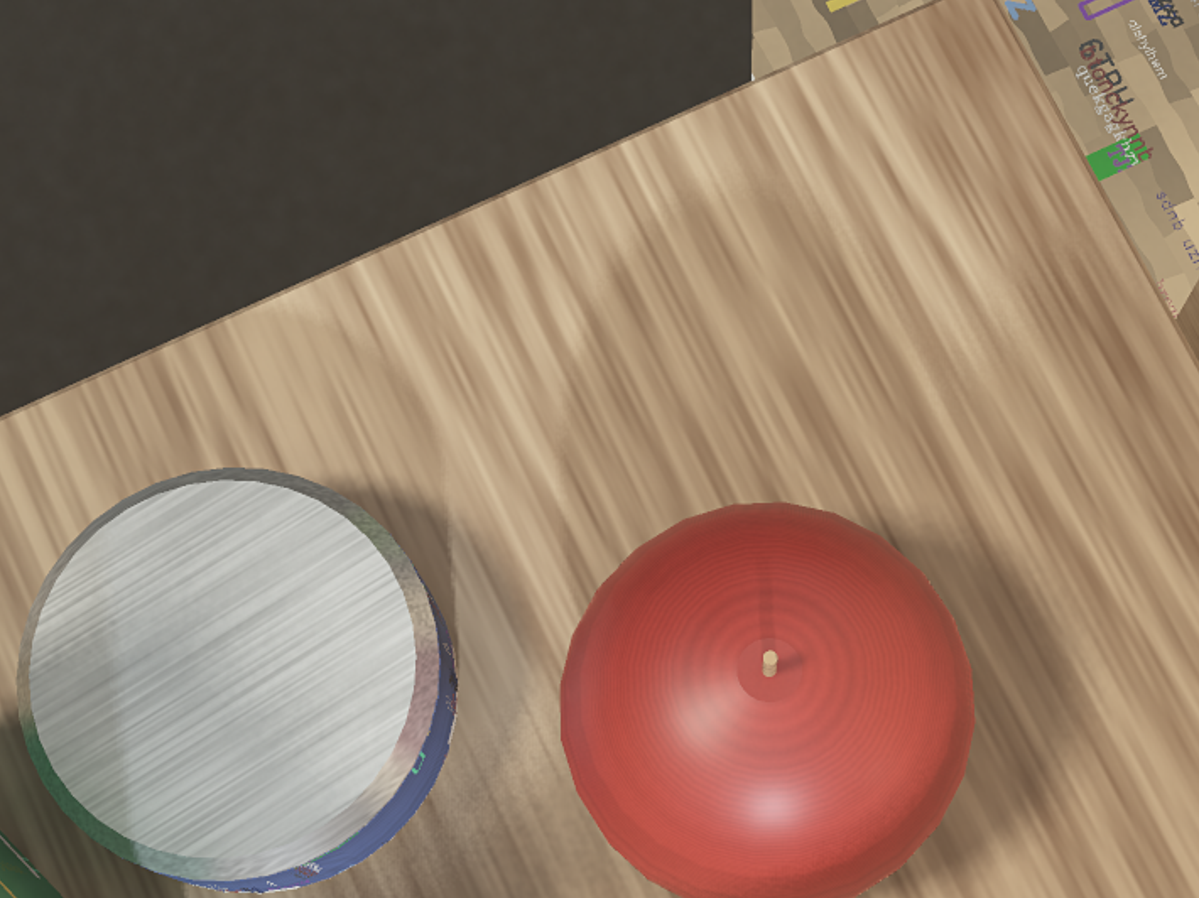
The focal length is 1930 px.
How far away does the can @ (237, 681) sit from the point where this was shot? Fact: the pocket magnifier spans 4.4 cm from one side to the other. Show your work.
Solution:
Actual span ≈ 8.4 cm
Opposite edges: (64, 813), (406, 556)
Apparent span = √((406 - 64)² + (813 - 556)²) = 428 px
Depth = focal length × actual span / apparent span = 1930 × 8.4 / 428 = 37.9 cm
